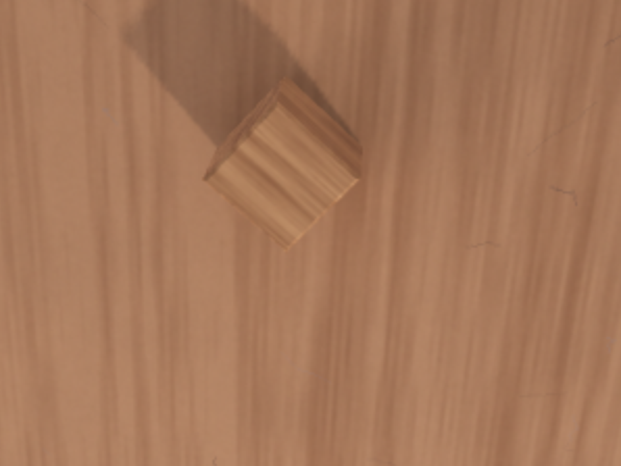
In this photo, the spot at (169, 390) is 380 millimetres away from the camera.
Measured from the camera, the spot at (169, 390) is 380 millimetres away.
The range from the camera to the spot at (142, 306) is 368 millimetres.
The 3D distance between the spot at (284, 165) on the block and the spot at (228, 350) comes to 89 millimetres.
